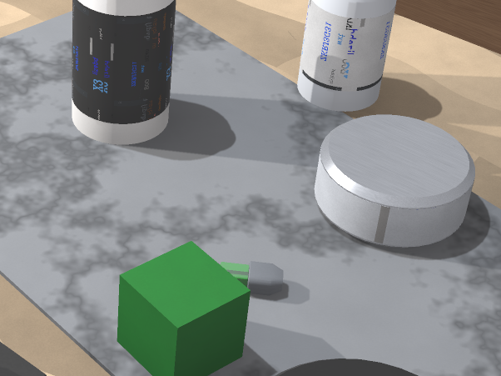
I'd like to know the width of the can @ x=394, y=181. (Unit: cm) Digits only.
8.3
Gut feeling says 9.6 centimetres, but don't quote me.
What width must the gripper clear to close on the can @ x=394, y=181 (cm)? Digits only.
8.3
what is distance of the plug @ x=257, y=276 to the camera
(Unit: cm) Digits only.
64.6
